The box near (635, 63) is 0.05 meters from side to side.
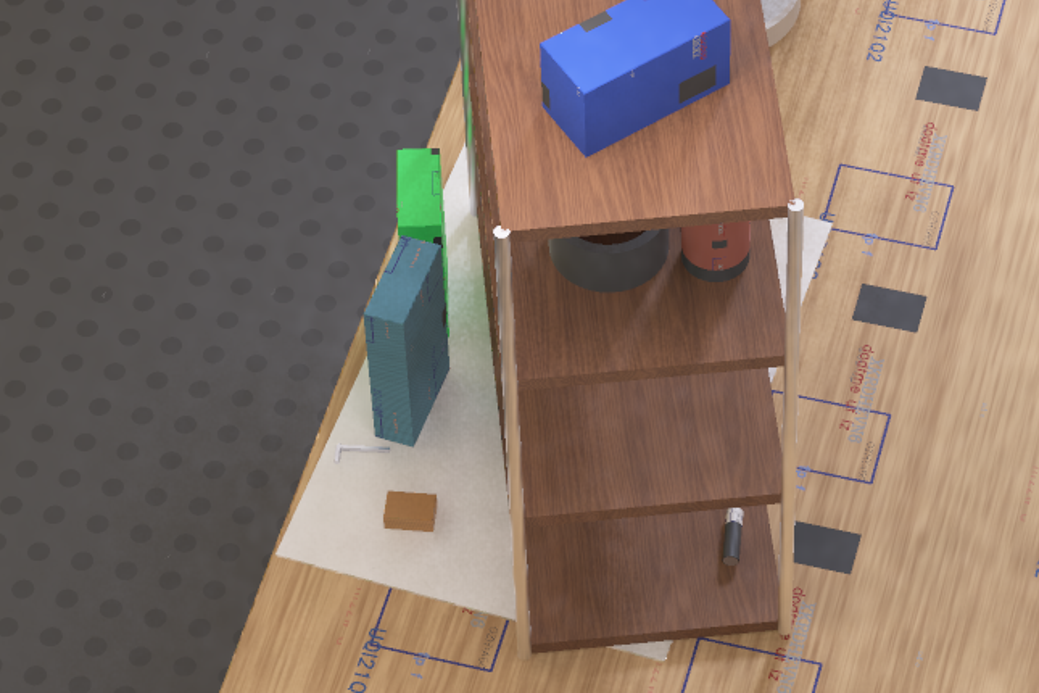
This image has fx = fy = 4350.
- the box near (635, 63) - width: 0.05 meters
